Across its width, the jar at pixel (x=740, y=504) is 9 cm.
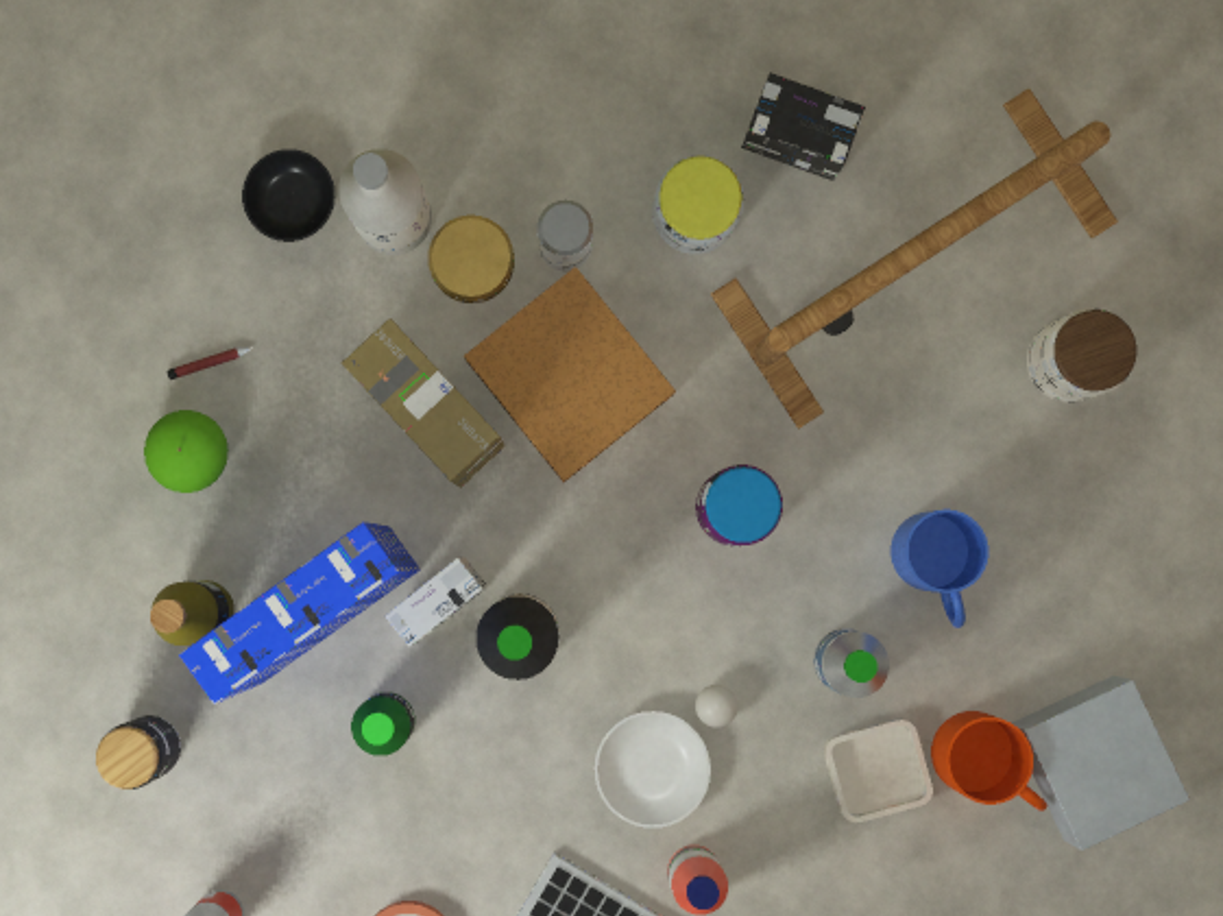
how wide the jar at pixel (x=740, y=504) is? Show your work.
Real span ≈ 9.0 cm (given)
Answer: 9.0 cm
